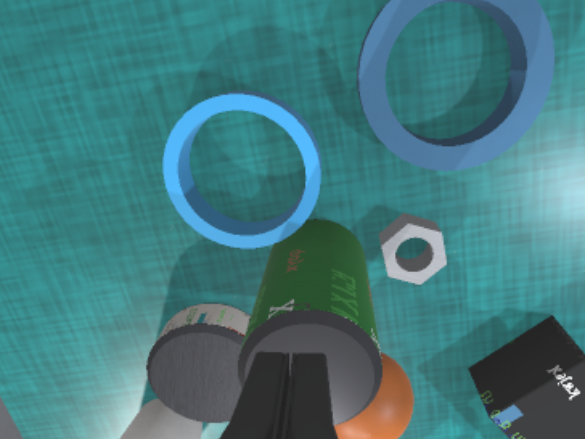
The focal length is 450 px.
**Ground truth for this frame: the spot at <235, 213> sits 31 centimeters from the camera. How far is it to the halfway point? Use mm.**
155 mm

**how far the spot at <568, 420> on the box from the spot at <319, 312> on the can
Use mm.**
~217 mm

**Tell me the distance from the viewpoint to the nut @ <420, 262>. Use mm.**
~300 mm

